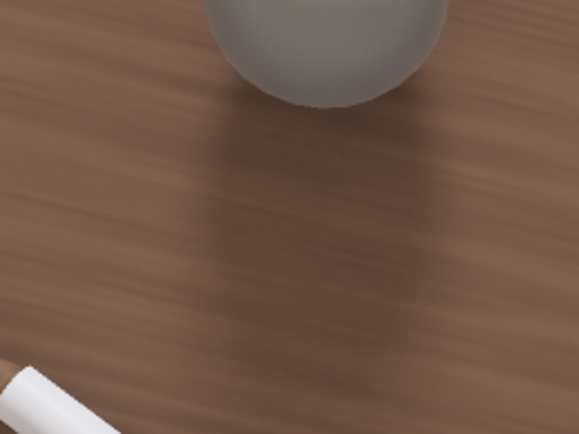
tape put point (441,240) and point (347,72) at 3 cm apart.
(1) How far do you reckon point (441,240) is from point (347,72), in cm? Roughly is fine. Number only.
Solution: 3
